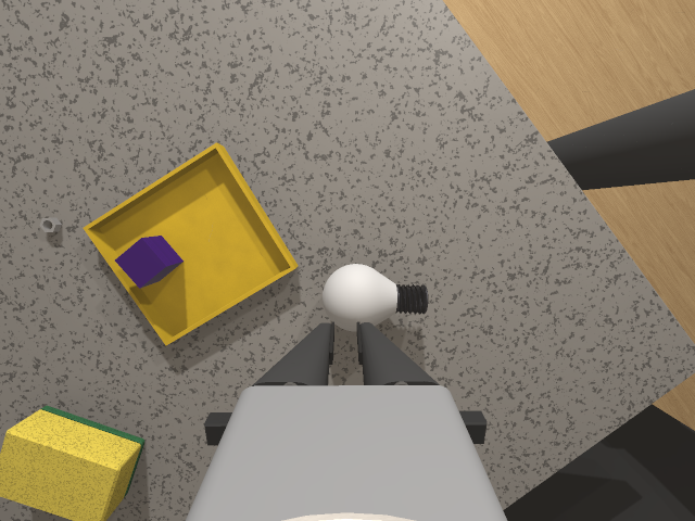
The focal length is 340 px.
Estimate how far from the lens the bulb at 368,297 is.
Close to 26.4 cm.

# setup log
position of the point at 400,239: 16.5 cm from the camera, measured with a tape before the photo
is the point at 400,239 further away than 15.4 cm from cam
Yes

